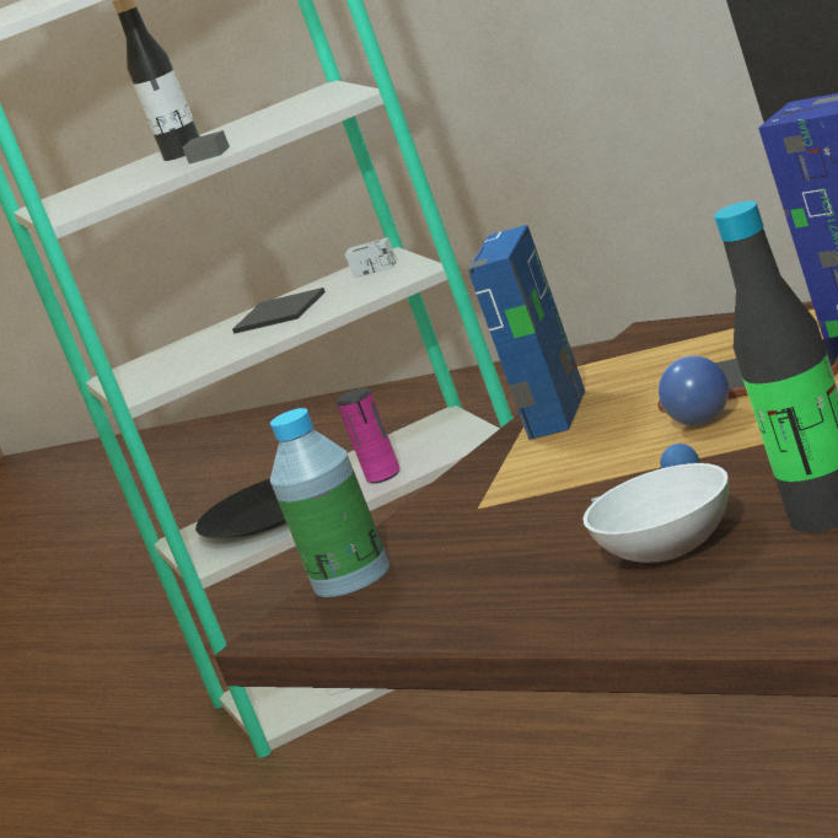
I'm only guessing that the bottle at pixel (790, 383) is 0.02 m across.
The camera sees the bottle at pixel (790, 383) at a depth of 1.66 m.
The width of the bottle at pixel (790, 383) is 0.06 m.
